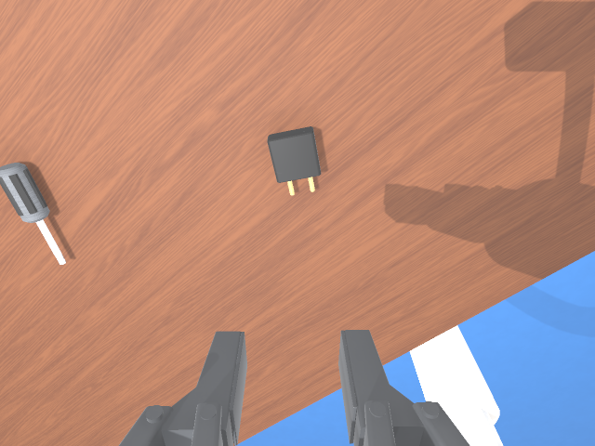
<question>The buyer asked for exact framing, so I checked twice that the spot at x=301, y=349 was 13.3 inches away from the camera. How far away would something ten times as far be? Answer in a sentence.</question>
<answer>That would be 133 inches.</answer>
